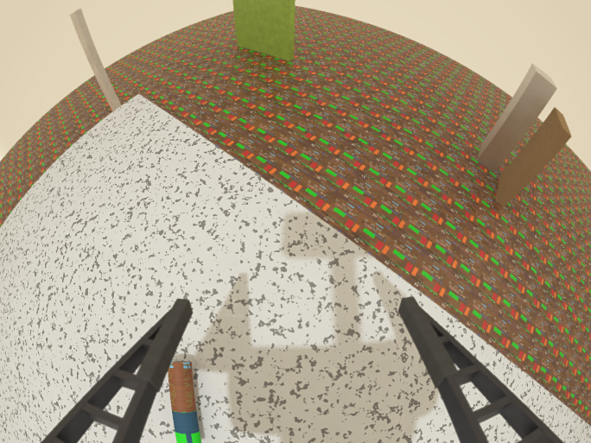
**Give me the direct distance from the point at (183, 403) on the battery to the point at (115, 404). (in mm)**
79 millimeters

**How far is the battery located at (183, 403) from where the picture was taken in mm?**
124 millimeters

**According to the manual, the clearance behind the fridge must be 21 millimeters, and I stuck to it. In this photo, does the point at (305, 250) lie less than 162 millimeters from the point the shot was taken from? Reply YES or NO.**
NO

